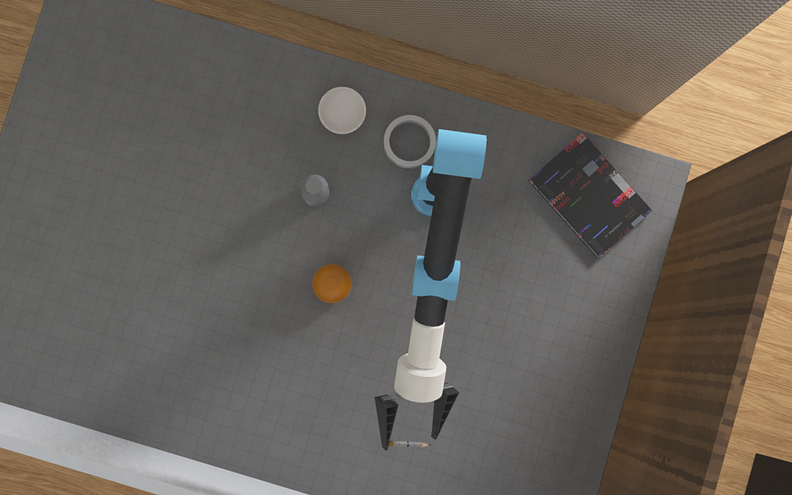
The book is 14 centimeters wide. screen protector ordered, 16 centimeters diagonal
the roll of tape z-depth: 254 centimeters
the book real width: 14 centimeters
